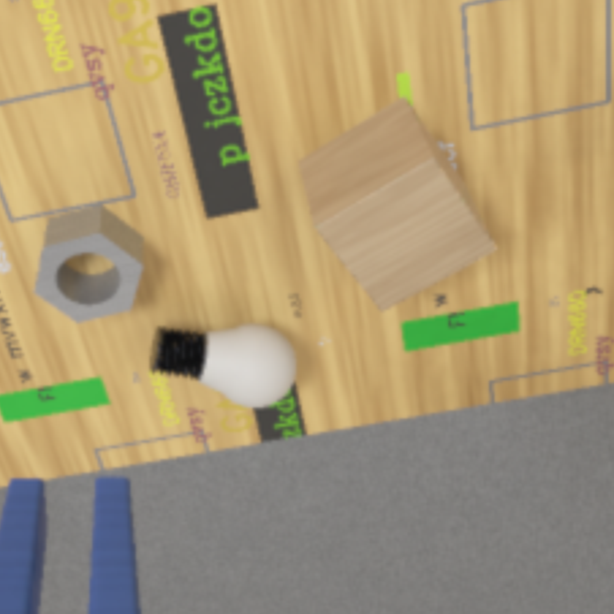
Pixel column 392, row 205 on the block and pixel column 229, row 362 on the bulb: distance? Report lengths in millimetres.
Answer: 85 mm.
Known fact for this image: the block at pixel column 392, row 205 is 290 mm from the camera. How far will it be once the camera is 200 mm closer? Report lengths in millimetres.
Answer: 90 mm.
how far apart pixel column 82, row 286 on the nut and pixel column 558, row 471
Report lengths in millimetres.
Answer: 1236 mm.
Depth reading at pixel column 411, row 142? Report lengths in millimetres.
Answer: 293 mm.
